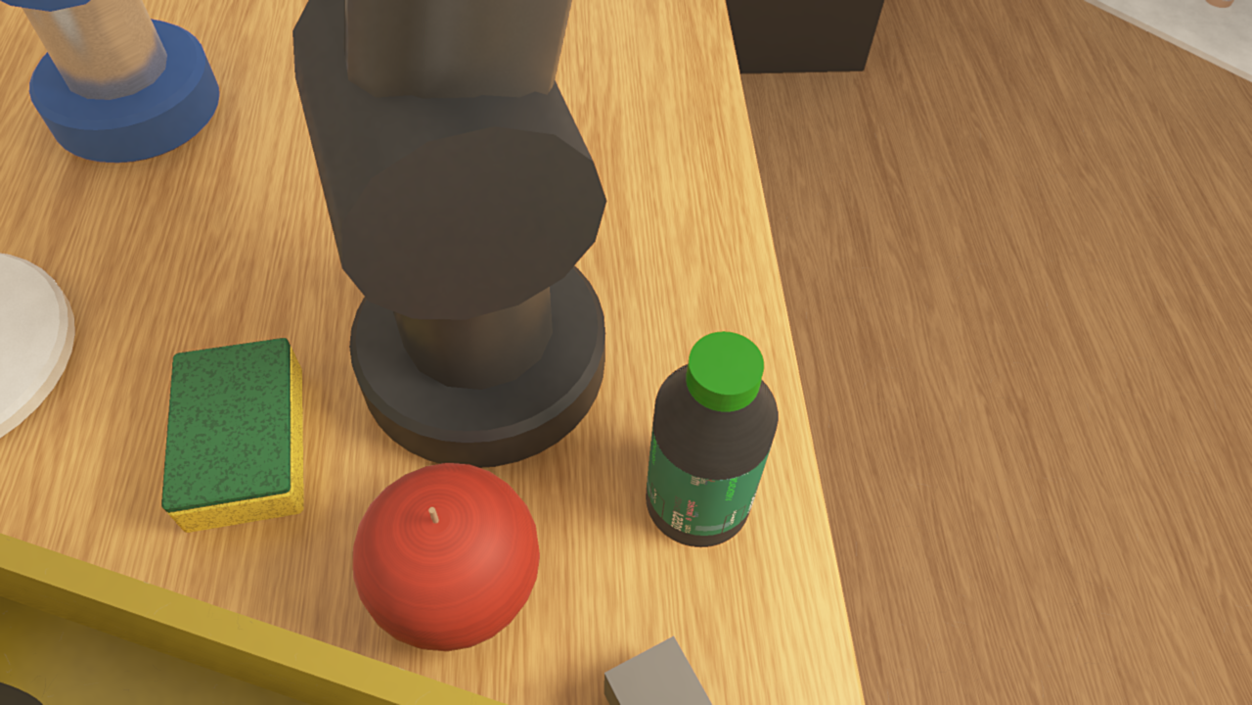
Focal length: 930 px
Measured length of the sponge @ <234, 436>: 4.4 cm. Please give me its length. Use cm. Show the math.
Real size = 4.4 cm (given)
Answer: 4.4 cm
